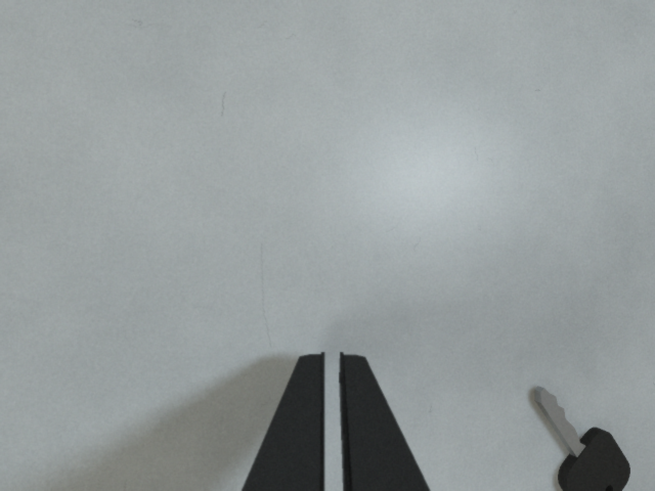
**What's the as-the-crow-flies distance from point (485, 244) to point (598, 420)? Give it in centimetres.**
8.1

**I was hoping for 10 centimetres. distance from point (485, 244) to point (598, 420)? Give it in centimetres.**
8.1

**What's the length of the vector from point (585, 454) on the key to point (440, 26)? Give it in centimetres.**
14.9

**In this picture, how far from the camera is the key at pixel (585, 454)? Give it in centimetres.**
16.8

